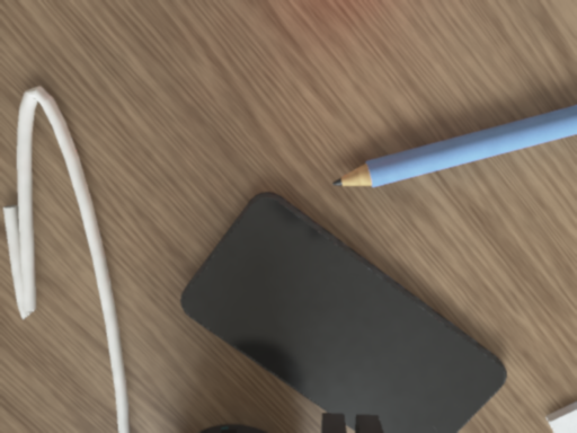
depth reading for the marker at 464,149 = 21 cm
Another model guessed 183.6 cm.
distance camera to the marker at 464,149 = 21 cm
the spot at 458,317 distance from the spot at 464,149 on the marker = 8.6 cm
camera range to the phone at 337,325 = 23.5 cm
